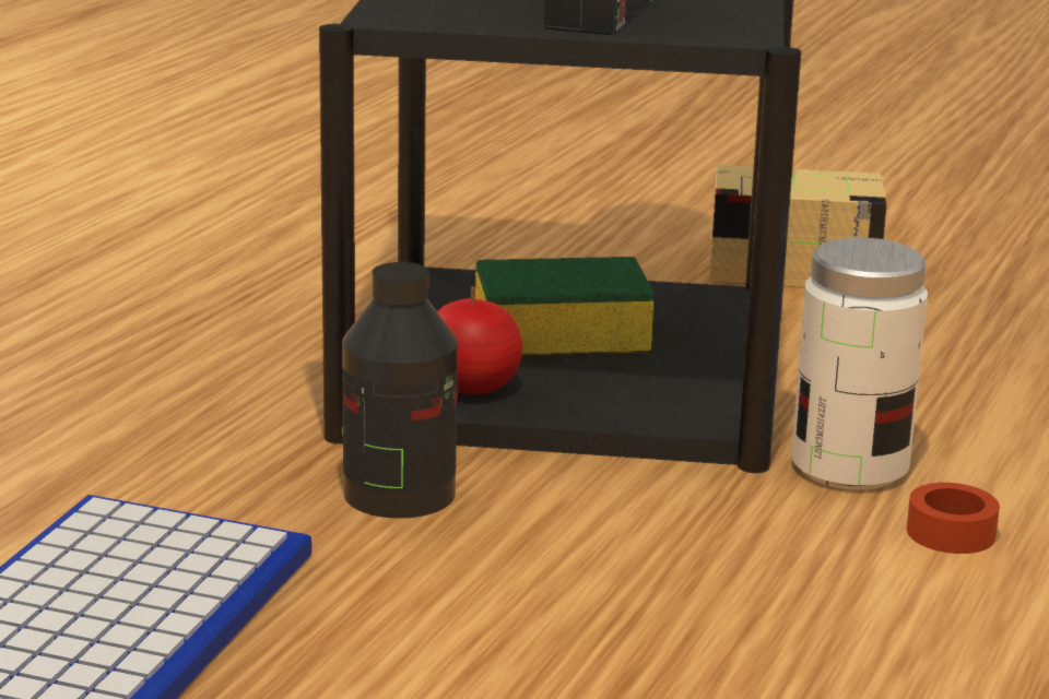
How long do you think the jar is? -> I'd say 14 centimeters.
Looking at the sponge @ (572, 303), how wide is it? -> 9.4 centimeters, roughly.
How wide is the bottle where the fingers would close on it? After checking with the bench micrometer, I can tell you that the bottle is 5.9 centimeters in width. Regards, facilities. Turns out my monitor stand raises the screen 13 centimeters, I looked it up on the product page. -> 5.9 centimeters
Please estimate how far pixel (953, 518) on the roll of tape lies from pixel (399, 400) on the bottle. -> I get 29.1 centimeters.
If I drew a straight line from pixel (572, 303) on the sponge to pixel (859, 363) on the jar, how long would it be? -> Straight line: 21.8 centimeters.
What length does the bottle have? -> 13.4 centimeters.
